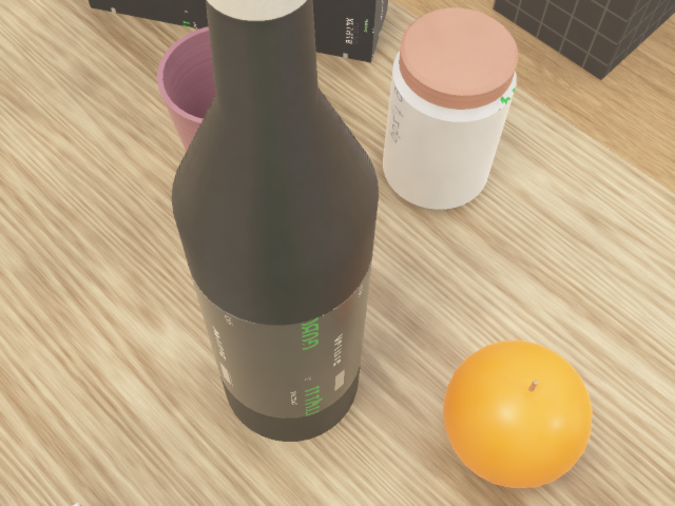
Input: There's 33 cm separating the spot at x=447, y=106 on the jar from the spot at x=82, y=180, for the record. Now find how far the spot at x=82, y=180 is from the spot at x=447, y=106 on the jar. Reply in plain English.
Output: The vector from the spot at x=447, y=106 on the jar to the spot at x=82, y=180 has a length of 33 cm.
